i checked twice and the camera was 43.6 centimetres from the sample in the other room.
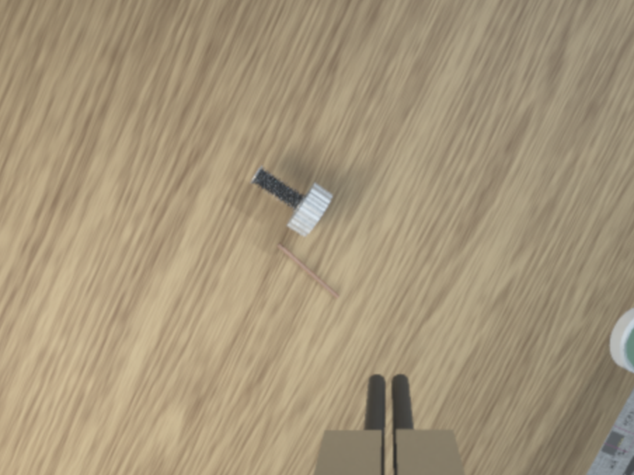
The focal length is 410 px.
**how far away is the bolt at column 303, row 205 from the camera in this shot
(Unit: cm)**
36.8 cm

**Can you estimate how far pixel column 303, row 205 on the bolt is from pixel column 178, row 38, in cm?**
17.4 cm

